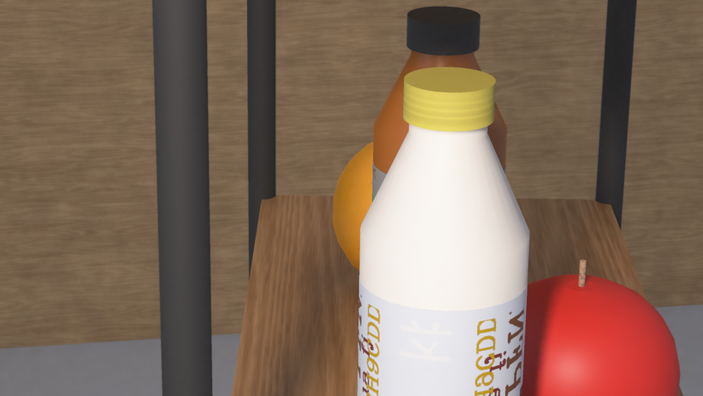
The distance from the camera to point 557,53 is 3492 millimetres.
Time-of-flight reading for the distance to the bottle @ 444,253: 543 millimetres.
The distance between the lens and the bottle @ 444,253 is 543 millimetres.
